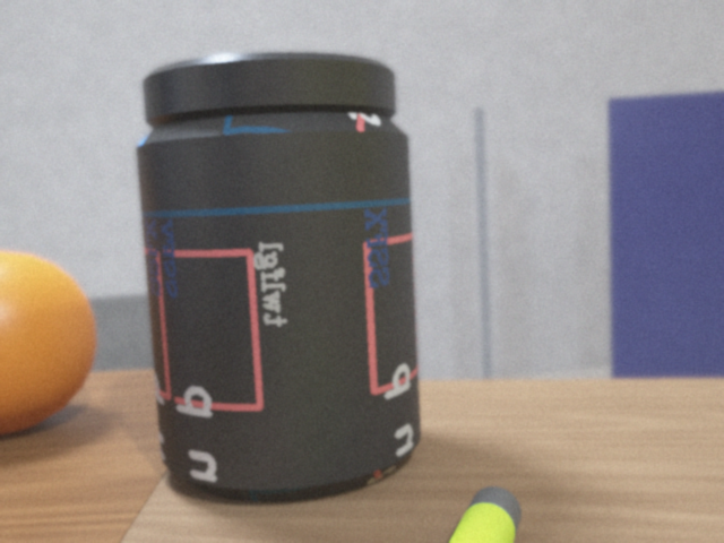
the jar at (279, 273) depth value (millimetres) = 183
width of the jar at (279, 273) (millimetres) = 74
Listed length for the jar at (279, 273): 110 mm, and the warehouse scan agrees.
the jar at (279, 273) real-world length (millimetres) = 110
